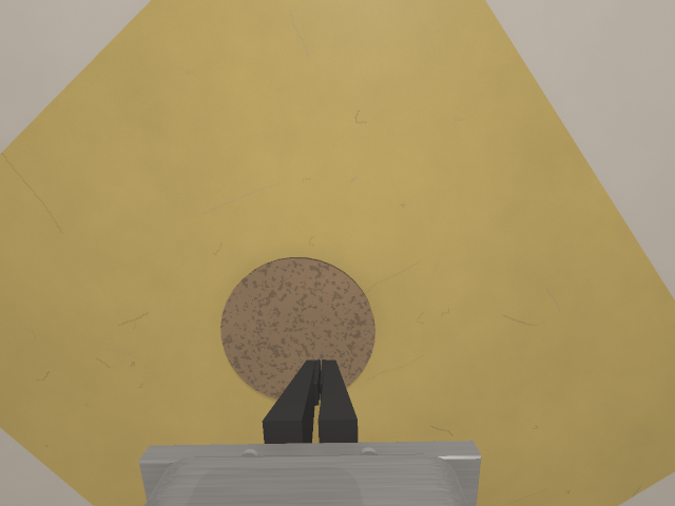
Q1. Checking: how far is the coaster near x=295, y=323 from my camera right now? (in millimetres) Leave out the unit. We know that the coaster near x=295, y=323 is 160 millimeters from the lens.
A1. 160

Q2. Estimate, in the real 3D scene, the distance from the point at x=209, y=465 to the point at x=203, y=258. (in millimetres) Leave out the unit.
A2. 104

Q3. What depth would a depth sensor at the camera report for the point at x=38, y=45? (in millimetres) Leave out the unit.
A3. 139

